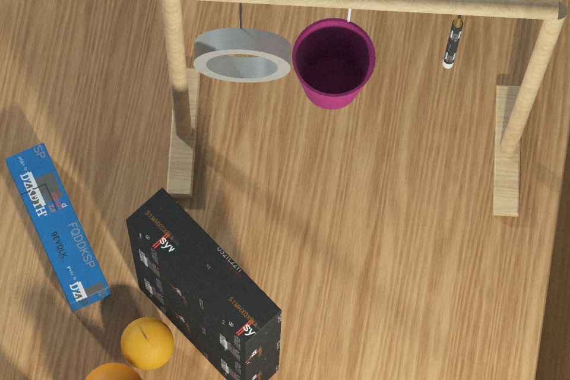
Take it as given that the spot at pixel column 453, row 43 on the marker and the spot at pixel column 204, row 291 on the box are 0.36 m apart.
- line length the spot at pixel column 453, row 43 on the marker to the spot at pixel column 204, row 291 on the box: 0.36 m.
